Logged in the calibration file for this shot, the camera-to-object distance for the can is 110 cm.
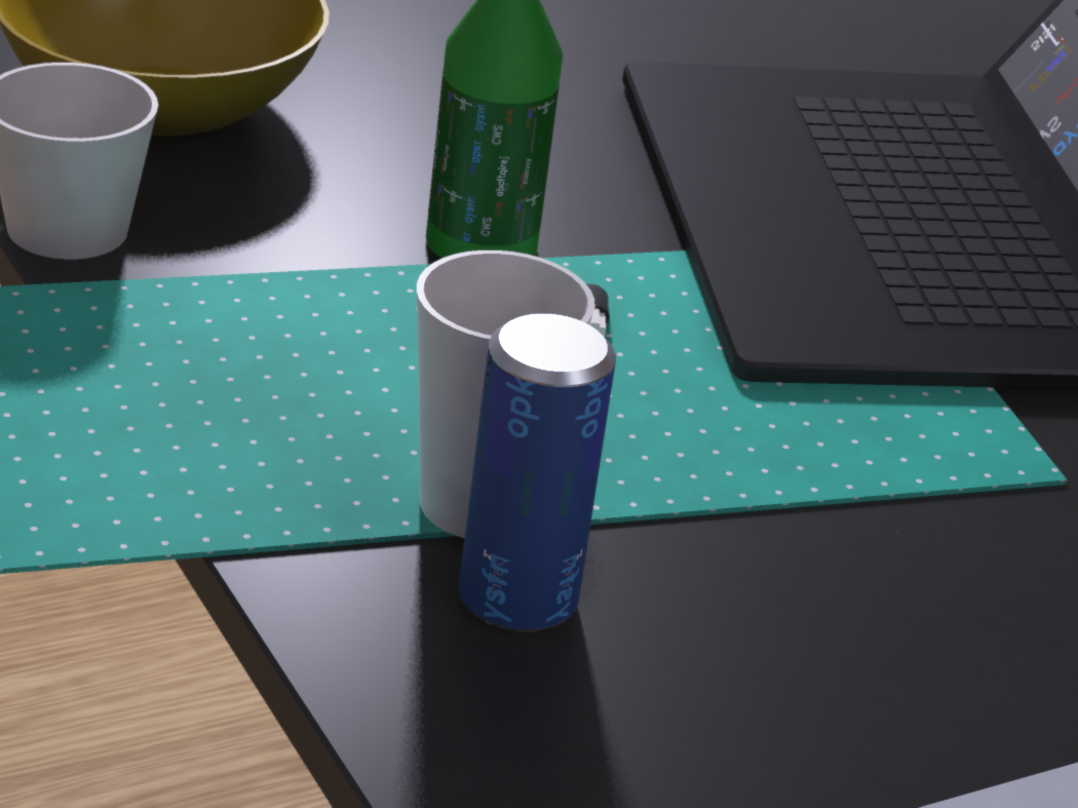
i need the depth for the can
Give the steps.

Depth = 110.0 cm (as stated)
So the depth is 110.0 cm.
